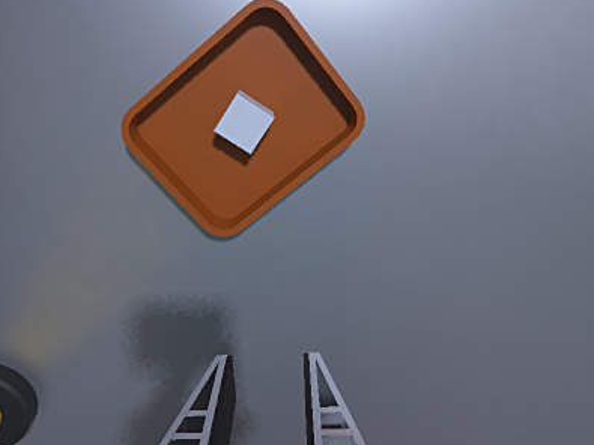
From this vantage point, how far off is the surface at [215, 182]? About 40.3 centimeters
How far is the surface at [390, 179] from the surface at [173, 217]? About 19.4 centimeters
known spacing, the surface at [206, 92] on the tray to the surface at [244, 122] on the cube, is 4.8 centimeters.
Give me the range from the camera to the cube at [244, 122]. About 33.8 centimeters
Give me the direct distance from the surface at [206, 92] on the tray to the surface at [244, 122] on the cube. 4.8 centimeters
